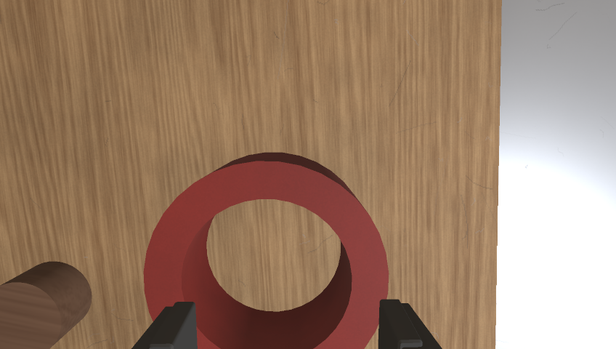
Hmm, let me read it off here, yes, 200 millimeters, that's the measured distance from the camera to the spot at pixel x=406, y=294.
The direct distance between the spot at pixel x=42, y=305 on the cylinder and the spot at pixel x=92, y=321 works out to 34 millimeters.
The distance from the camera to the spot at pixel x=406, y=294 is 200 millimeters.
